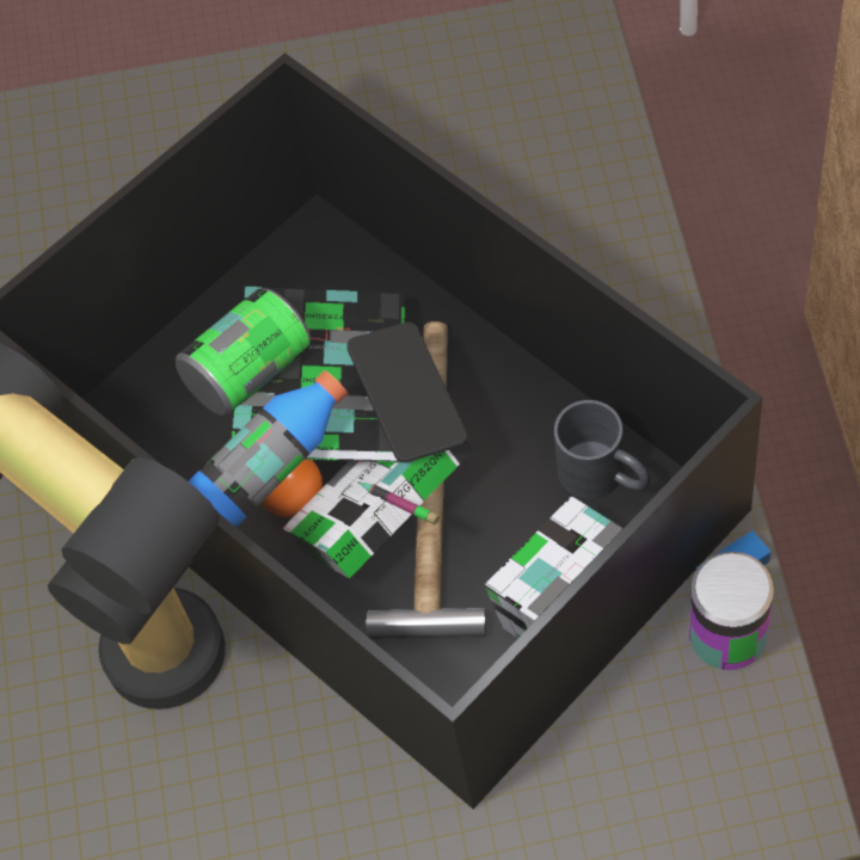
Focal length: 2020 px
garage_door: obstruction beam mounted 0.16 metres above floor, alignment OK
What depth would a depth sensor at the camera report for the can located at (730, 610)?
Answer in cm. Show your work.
Real size ≈ 7.1 cm
Edges: (691, 609), (770, 612)
Size in the image = √((770 - 691)² + (612 - 609)²) = 79 px
Distance = focal length × real size / size in the image = 2020 × 7.1 / 79 = 181.5 cm
